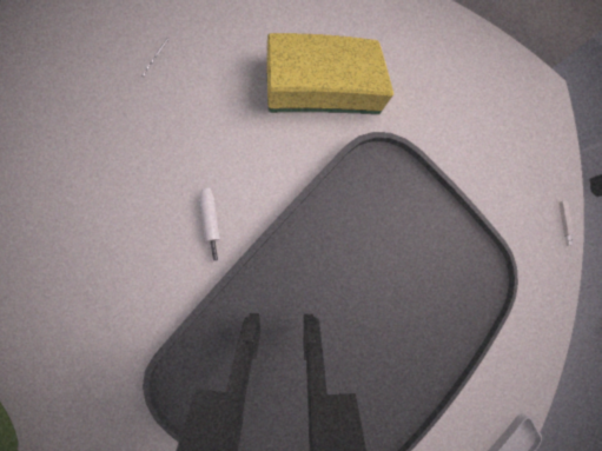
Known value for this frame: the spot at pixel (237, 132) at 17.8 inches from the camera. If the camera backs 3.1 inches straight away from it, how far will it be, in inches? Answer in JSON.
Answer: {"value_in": 20.9}
